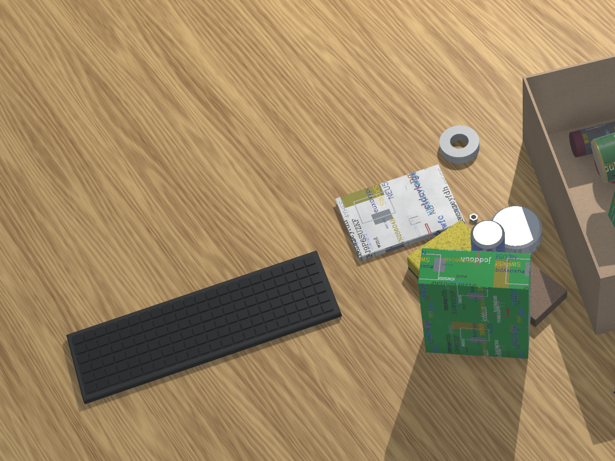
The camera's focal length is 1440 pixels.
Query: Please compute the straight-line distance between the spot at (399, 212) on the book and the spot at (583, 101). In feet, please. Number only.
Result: 1.2
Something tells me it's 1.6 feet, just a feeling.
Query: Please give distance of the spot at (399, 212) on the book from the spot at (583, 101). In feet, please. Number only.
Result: 1.2
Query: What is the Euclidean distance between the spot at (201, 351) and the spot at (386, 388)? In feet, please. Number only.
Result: 1
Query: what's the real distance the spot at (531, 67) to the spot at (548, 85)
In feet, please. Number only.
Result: 0.7
